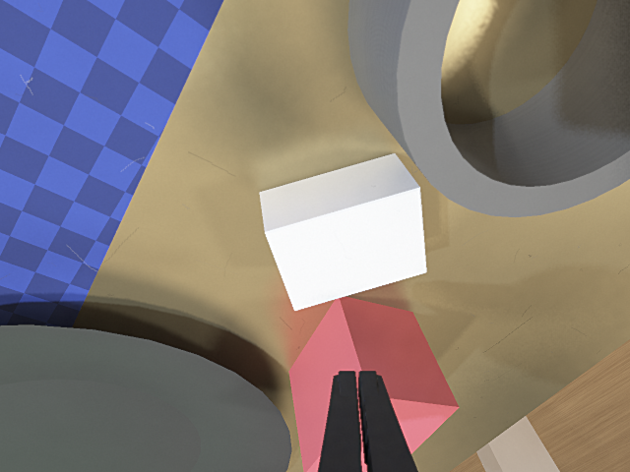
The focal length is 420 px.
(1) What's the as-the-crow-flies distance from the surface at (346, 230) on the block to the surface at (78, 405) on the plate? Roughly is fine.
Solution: 17 centimeters.
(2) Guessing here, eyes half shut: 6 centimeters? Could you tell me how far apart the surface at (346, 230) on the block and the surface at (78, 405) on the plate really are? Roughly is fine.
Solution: 17 centimeters.
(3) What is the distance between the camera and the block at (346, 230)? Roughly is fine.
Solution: 15 centimeters.
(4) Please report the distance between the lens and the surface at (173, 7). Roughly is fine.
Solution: 12 centimeters.
